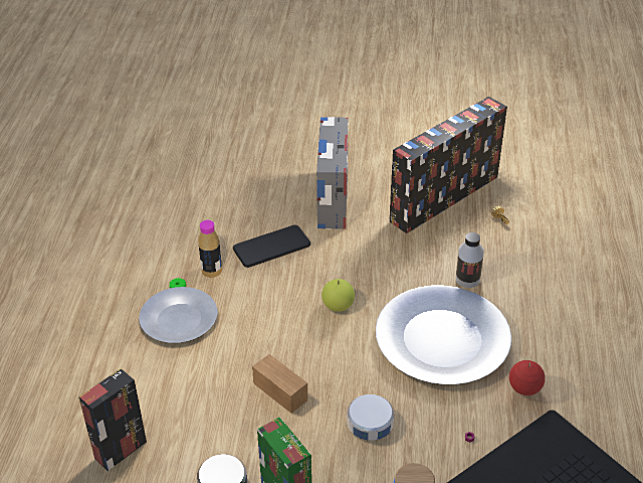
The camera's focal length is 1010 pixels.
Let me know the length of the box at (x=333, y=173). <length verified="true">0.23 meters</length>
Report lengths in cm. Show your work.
Physical size ≈ 23.0 cm (given)
Answer: 23.0 cm
